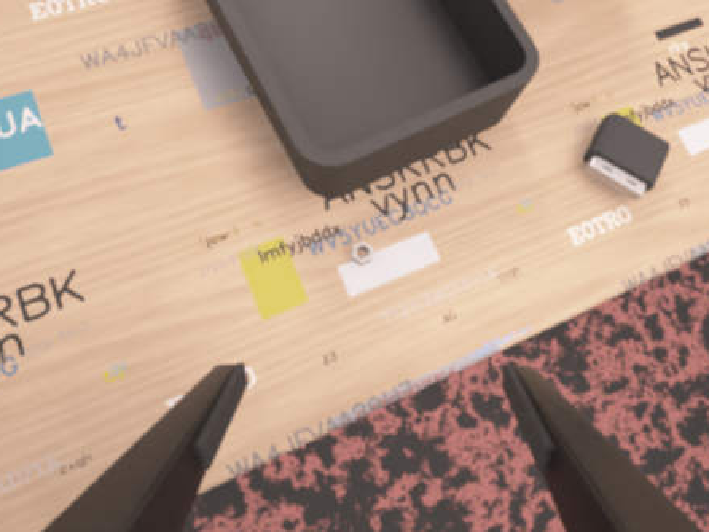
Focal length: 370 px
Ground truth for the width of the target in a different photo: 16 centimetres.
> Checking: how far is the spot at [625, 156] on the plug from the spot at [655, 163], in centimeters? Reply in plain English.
1.7 centimetres or so.
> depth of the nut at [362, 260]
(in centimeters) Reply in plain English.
17.8 centimetres.
